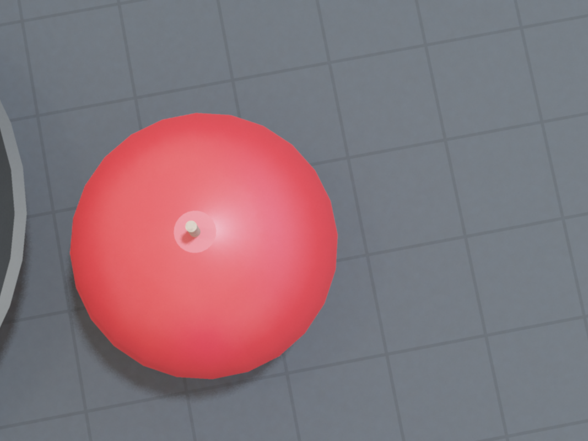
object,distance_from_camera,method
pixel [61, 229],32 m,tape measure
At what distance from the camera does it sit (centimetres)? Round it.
Roughly 32 centimeters. The 32 m figure must have the wrong number or unit.
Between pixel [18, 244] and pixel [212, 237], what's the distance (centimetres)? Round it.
6 centimeters
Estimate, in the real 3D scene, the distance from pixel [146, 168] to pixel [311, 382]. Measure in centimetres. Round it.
9 centimeters
